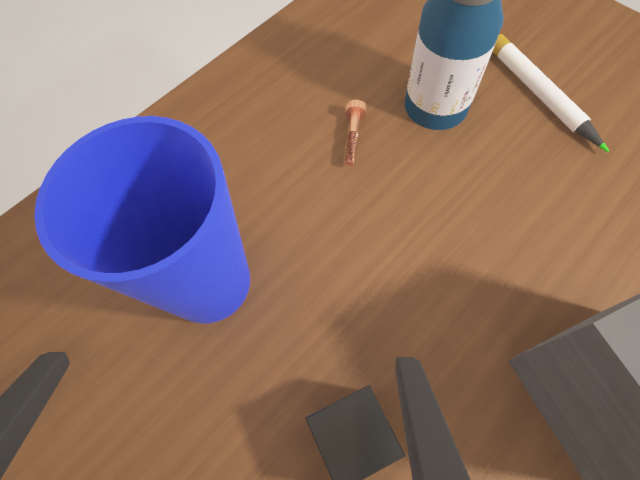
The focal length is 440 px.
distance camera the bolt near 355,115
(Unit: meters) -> 0.288 metres
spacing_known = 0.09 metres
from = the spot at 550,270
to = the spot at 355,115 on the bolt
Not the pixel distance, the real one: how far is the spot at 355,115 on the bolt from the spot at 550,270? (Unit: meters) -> 0.09 metres
